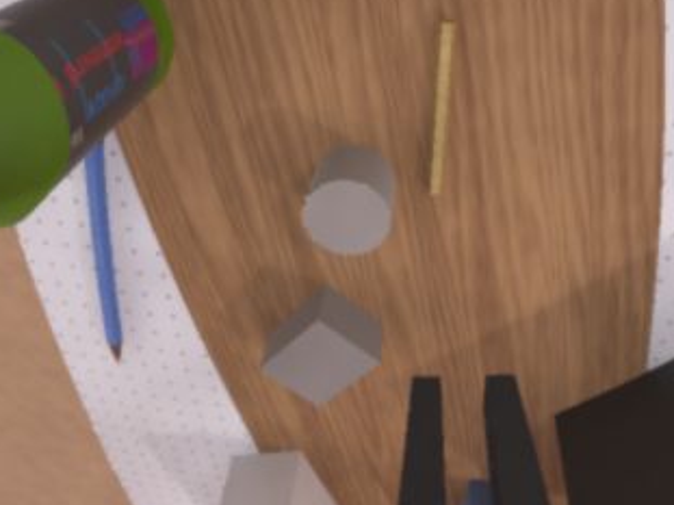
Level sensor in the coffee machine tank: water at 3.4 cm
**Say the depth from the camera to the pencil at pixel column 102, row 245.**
27 cm

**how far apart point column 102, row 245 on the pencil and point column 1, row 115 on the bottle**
14.2 cm

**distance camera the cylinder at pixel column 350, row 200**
21.6 cm

